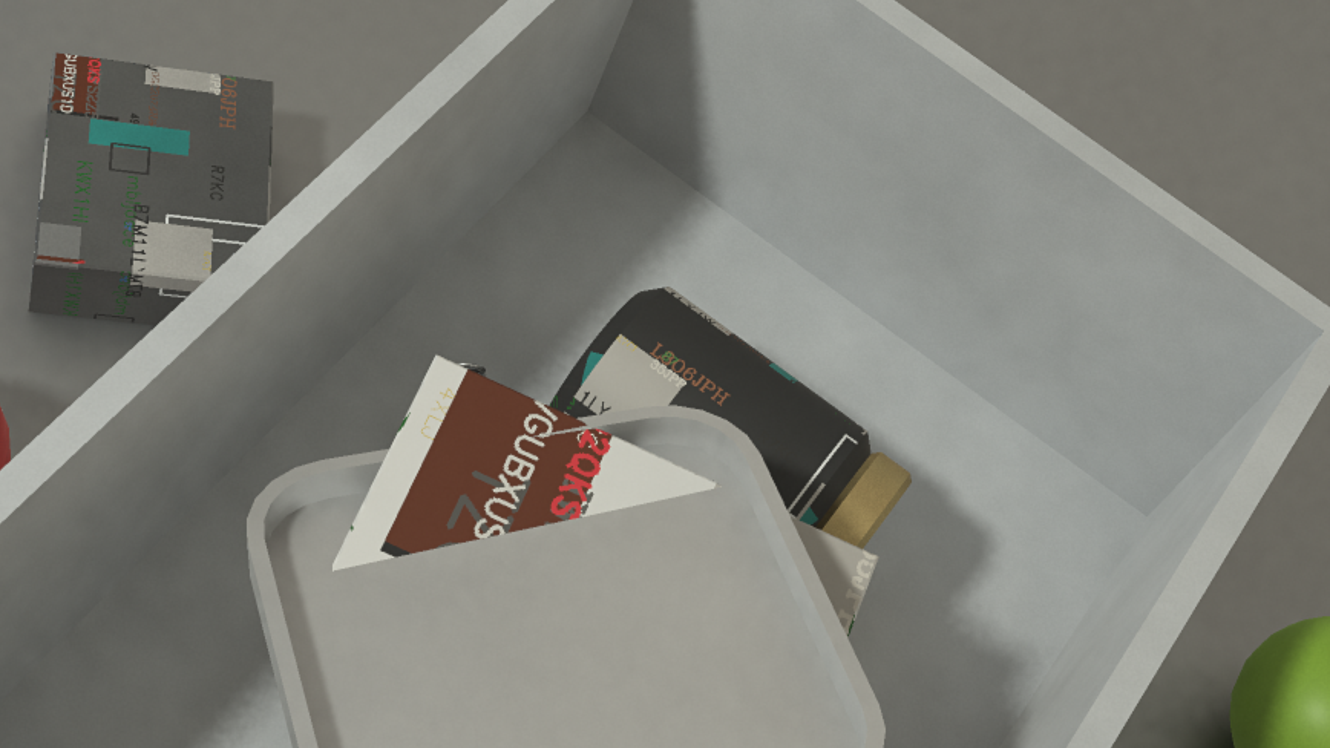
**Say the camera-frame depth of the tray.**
58.4 centimeters, roughly.

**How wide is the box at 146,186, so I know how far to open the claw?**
That'd be about 7 centimeters.

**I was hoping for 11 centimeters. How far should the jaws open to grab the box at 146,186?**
I'd say 7 centimeters.

